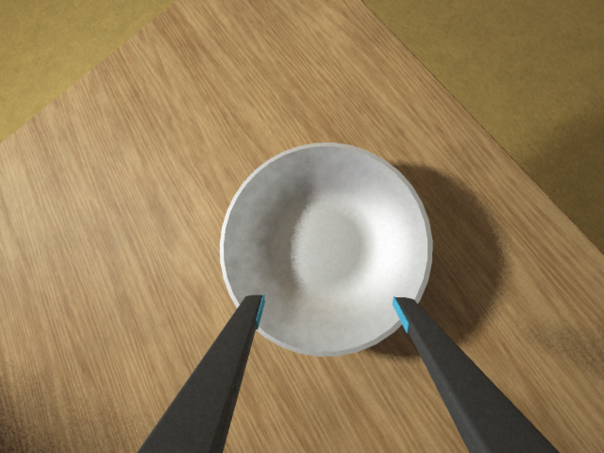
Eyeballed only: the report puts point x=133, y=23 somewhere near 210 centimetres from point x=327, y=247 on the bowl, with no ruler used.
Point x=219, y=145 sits 25.2 centimetres from the camera.
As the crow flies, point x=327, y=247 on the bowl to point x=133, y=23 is 158.7 centimetres.
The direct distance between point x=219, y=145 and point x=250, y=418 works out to 24.7 centimetres.
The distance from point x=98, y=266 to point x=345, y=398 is 27 centimetres.
